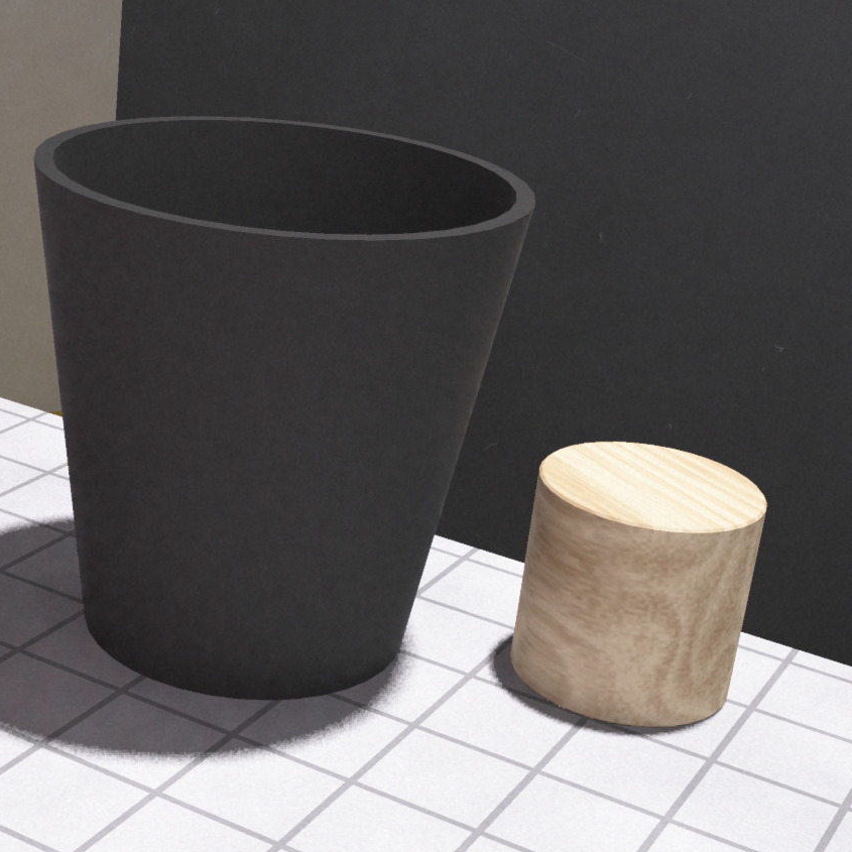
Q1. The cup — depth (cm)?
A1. ~27 cm.

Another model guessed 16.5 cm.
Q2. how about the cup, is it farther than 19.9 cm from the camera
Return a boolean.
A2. True

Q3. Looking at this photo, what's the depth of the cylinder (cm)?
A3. ~29.3 cm.

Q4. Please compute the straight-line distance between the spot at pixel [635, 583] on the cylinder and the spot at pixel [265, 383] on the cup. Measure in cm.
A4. ~7.1 cm.

